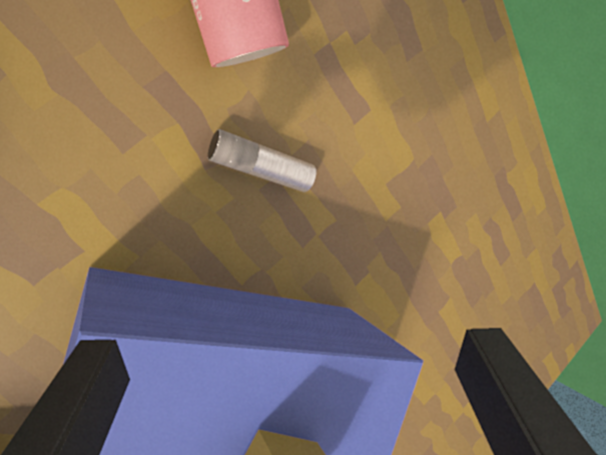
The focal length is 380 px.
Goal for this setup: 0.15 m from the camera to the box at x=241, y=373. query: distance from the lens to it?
about 0.131 m
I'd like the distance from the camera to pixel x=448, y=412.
about 0.293 m
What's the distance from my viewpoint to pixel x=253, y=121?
about 0.178 m
